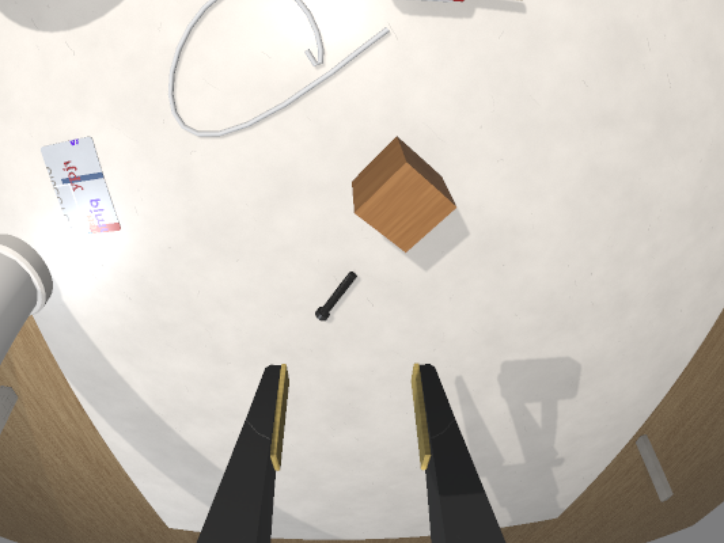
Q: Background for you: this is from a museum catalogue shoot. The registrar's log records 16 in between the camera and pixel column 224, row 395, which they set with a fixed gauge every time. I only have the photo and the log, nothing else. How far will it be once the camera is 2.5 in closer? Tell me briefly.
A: That would be 13.5 in.
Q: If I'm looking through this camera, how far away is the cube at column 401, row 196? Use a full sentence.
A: The depth at the cube at column 401, row 196 is 9.5 in.
